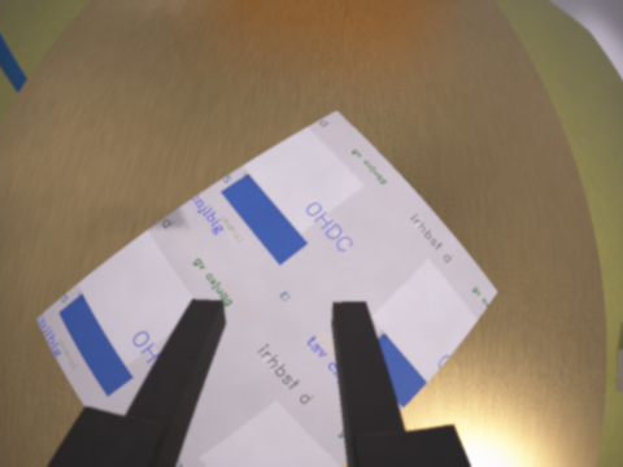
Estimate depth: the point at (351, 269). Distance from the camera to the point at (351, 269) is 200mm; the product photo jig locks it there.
200mm.
